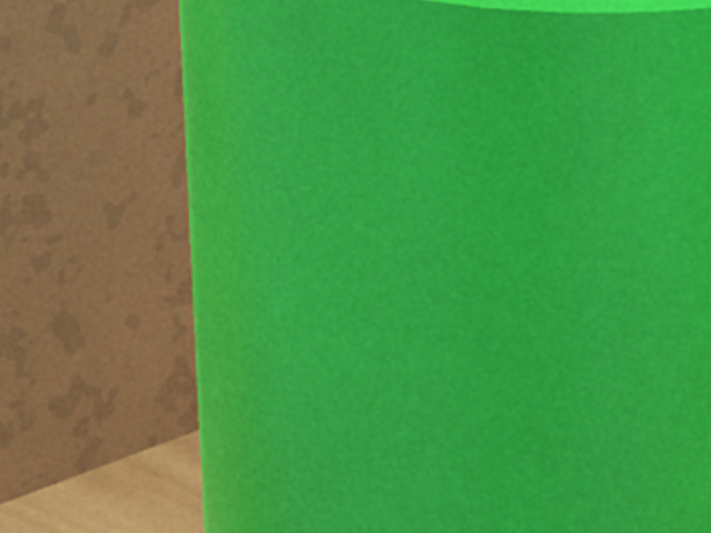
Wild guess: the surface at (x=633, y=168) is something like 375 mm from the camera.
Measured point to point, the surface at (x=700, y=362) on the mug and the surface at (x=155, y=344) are 137 mm apart.
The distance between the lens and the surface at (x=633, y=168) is 489 mm.
